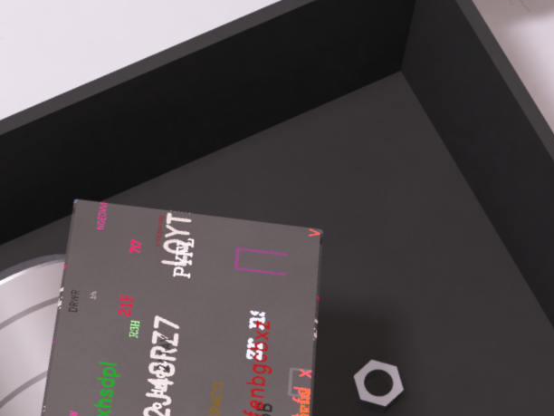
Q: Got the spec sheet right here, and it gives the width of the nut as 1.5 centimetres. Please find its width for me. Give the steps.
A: True size = 1.5 cm (from the question)
No estimate is needed, so the answer is 1.5 cm.
